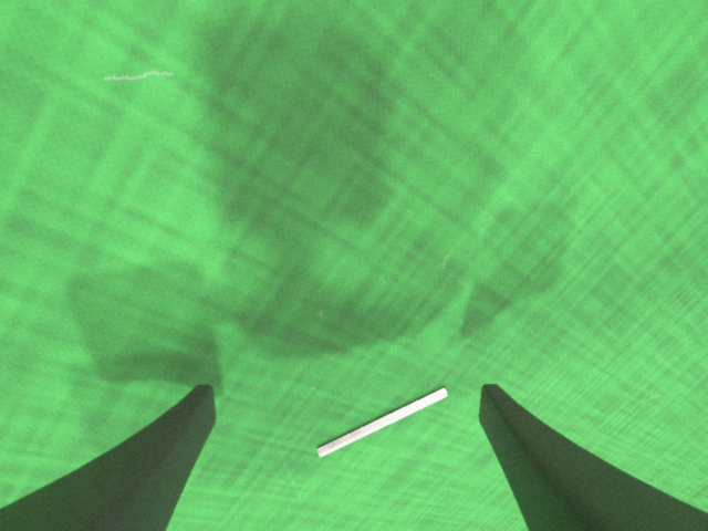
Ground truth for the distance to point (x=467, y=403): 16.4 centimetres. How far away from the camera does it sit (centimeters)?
The depth is 16.4 centimetres.
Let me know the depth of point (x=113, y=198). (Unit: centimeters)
The depth is 9.1 centimetres.
